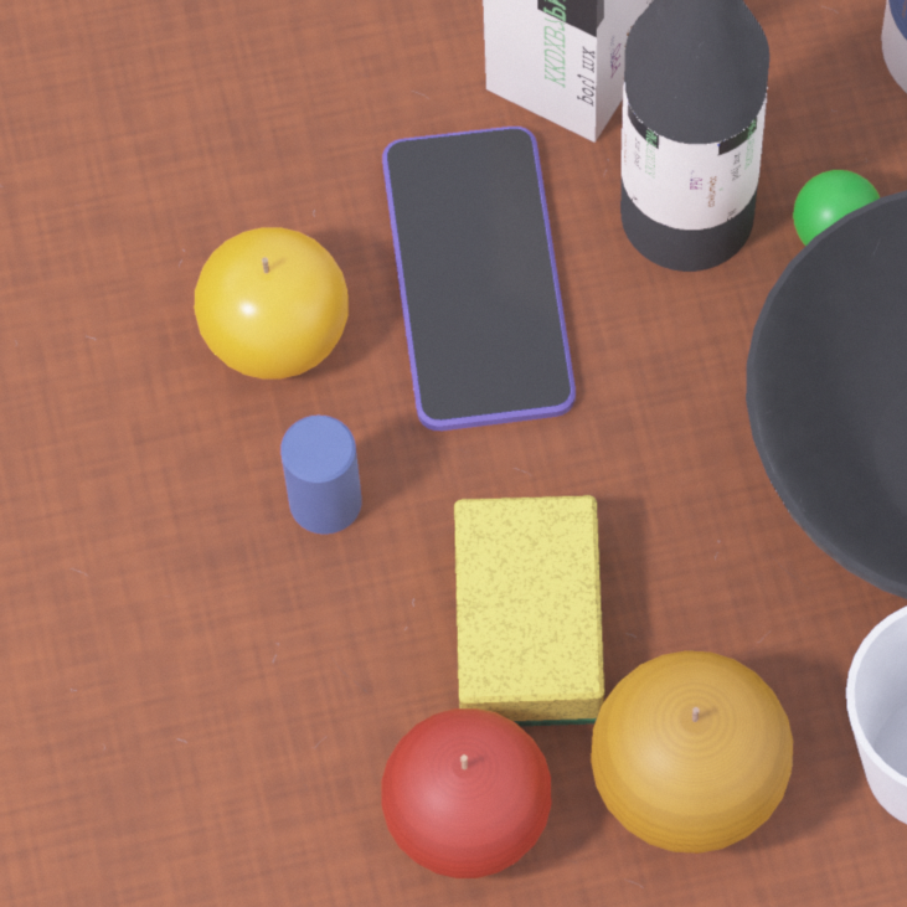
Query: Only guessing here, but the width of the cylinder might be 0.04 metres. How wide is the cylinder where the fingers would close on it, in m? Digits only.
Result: 0.03
